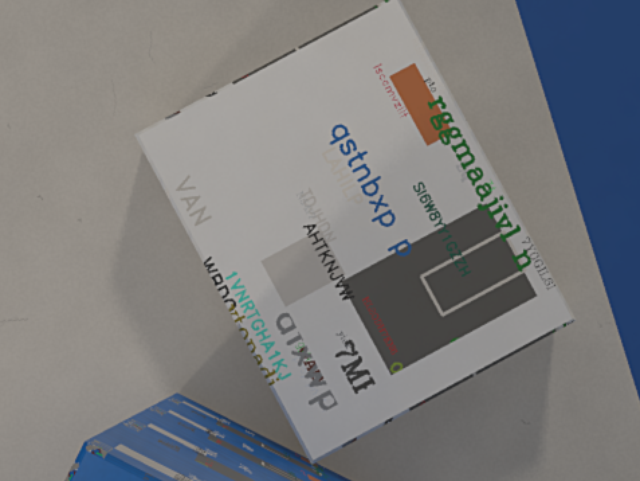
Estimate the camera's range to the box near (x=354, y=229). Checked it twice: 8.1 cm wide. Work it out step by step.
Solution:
Actual size ≈ 8.1 cm (your figure)
Opposite edges: (223, 299), (485, 156)
Size in the image = √((485 − 223)² + (299 − 156)²) = 298 px
Focal length ≈ 1480 px
Depth = focal length × actual size / size in the image = 1480 × 8.1 / 298 = 40.2 cm
